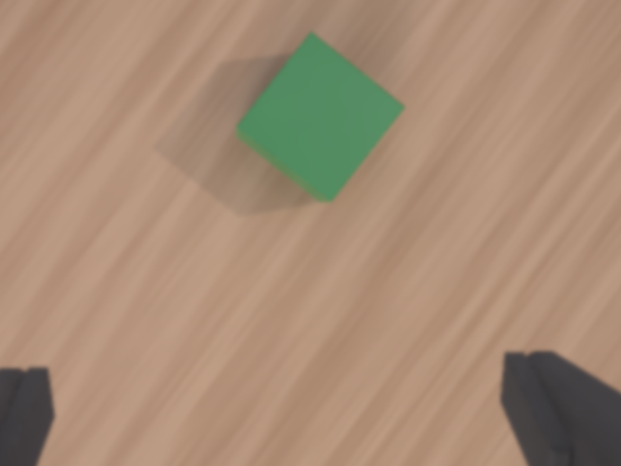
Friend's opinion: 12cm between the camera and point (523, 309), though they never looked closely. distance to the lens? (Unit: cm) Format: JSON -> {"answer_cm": 23.2}
